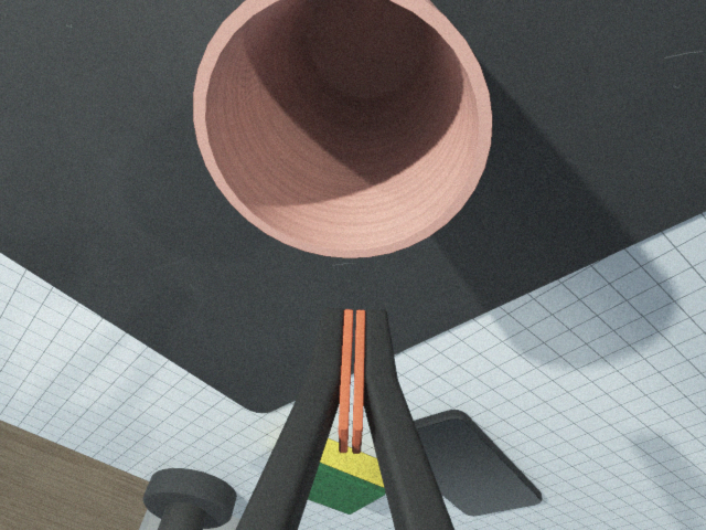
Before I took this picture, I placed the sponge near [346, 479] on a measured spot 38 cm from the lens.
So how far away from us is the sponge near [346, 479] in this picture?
38 cm

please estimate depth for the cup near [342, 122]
approx. 18.6 cm

